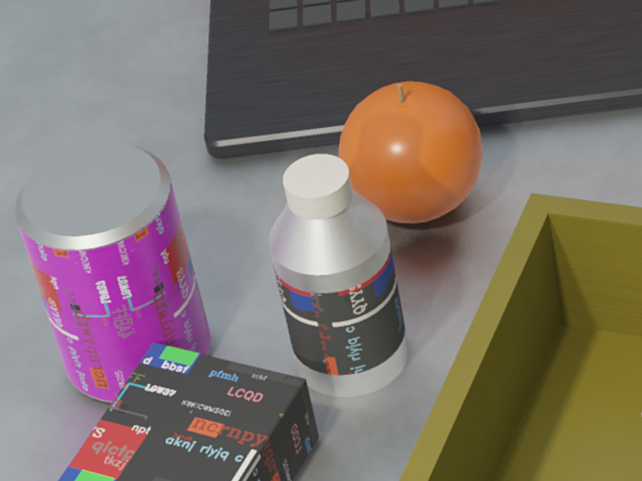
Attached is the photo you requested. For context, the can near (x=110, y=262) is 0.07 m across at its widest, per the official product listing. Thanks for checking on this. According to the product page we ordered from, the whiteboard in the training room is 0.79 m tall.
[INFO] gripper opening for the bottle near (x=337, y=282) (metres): 0.05
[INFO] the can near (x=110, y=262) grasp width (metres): 0.07
